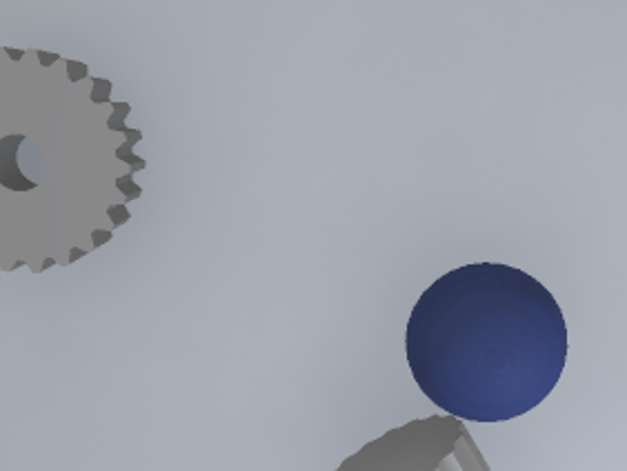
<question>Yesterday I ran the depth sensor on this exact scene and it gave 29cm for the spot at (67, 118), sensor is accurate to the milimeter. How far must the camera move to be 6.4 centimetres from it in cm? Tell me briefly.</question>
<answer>That would be 22.6 centimetres.</answer>
